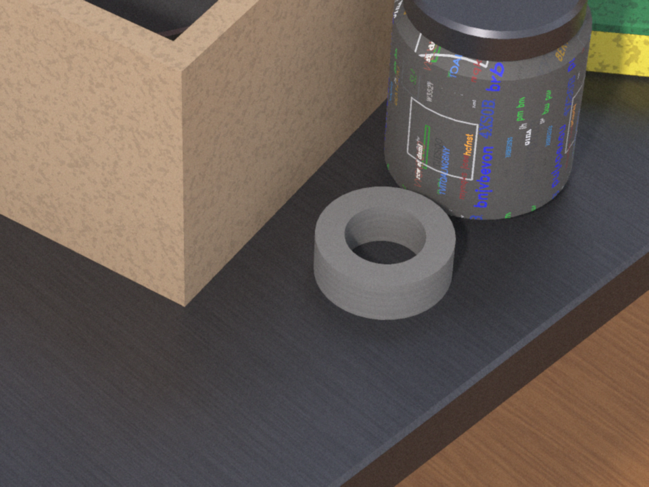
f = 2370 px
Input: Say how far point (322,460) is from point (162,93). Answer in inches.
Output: 5.8 in.
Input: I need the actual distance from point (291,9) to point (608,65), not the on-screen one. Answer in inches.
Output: 7.4 in.
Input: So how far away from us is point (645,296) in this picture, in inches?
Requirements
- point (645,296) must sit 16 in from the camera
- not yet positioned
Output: 77.1 in.
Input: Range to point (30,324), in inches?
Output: 35.8 in.
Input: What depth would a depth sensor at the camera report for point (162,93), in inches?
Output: 33.4 in.
